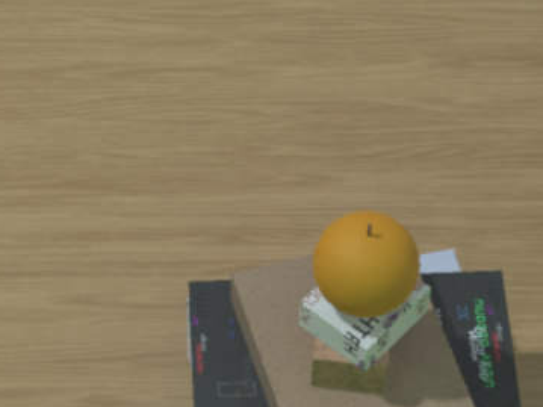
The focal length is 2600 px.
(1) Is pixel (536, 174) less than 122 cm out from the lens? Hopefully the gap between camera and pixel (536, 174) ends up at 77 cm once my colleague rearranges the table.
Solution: Nope
